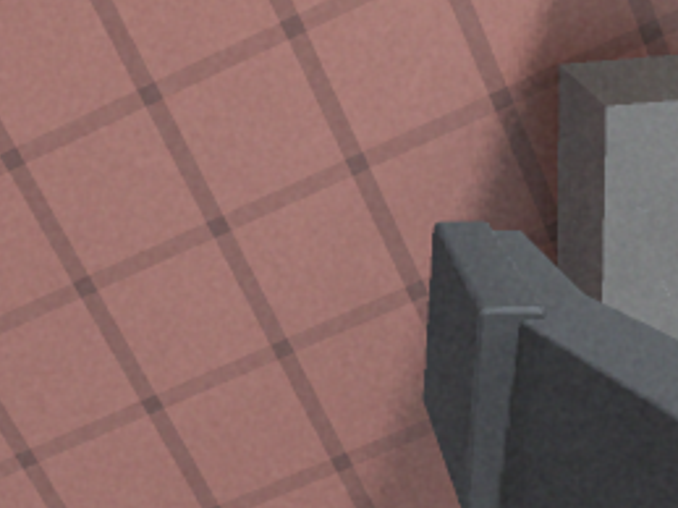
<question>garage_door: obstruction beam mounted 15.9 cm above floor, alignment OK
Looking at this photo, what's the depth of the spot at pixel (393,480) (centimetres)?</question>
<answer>41.6</answer>
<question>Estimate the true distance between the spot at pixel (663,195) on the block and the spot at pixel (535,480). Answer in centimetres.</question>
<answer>21.9</answer>
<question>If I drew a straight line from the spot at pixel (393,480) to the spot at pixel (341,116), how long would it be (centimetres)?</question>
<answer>13.3</answer>
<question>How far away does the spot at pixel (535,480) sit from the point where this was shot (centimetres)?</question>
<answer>12.7</answer>
